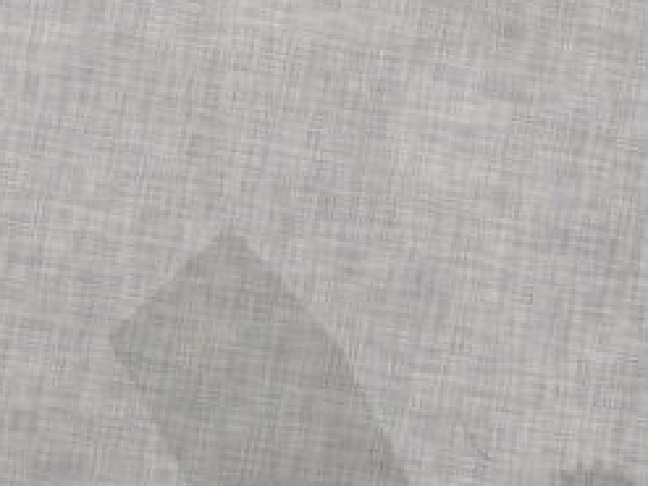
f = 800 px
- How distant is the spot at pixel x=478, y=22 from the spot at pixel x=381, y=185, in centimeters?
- Roughly 5.4 cm.
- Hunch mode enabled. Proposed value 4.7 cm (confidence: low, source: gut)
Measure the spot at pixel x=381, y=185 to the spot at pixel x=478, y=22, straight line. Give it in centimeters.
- Roughly 5.4 cm.
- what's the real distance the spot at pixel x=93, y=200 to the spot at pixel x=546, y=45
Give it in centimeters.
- Roughly 13.4 cm.
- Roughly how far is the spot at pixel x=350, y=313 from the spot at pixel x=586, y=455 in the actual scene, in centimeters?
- Roughly 7.6 cm.
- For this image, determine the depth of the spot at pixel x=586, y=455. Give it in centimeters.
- Roughly 23.3 cm.
